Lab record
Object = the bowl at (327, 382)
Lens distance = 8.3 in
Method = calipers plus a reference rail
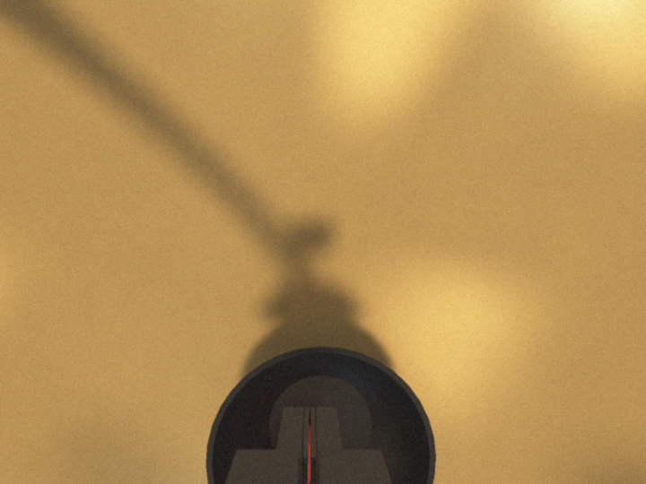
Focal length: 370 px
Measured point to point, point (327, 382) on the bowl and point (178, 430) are 3.6 in apart.
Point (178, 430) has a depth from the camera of 8.4 in.
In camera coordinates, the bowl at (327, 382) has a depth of 8.3 in.
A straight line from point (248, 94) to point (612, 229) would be 9 in long.
